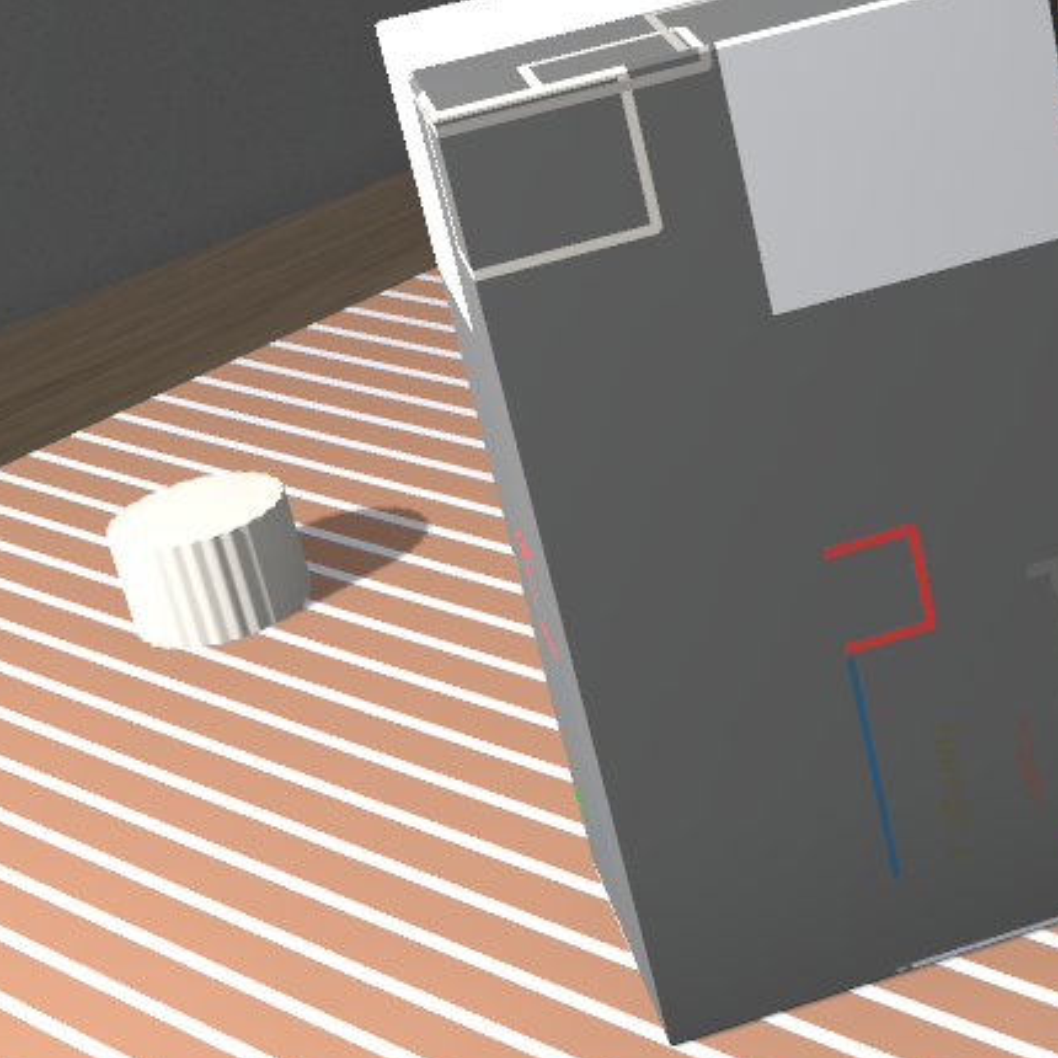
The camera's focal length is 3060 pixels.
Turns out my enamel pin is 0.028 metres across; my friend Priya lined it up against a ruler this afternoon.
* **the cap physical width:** 0.04 metres
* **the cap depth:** 0.68 metres
